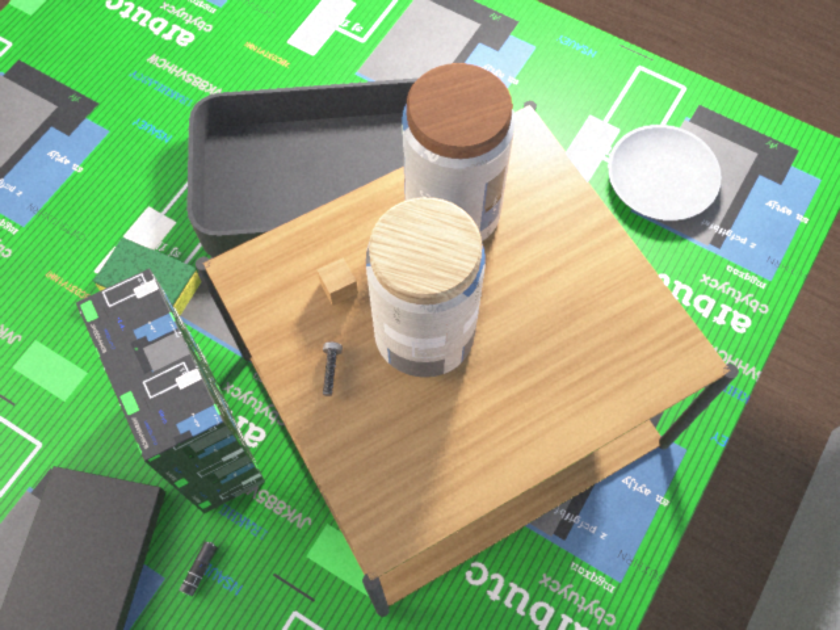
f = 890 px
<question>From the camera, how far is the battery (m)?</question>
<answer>0.84 m</answer>
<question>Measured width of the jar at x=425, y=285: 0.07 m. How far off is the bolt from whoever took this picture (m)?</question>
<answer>0.66 m</answer>
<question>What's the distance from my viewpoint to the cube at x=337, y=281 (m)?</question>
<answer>0.67 m</answer>
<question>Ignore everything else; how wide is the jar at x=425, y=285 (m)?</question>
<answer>0.07 m</answer>
